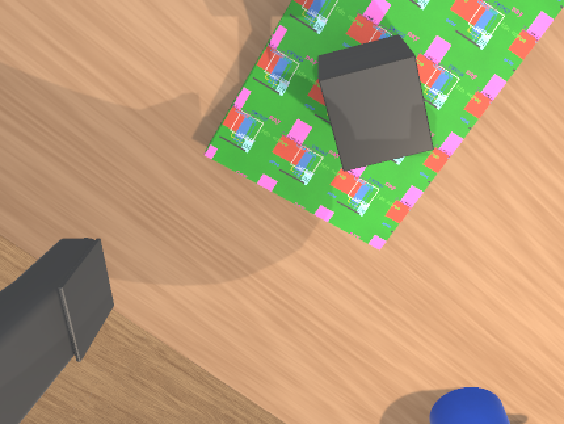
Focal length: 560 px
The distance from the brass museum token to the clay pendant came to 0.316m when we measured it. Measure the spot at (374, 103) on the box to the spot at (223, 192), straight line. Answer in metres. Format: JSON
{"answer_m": 0.18}
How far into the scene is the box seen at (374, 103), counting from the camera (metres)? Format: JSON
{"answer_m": 0.34}
